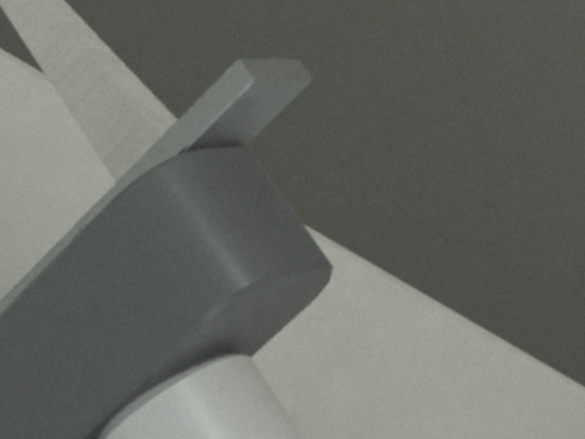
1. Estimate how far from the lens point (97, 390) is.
The depth is 38.7 cm.
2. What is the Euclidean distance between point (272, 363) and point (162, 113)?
About 39 cm apart.
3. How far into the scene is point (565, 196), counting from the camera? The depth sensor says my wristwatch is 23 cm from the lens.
Close to 149.8 cm.
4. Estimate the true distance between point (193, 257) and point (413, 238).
It comes to 113.1 cm.
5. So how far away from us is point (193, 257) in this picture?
Around 37.4 cm.
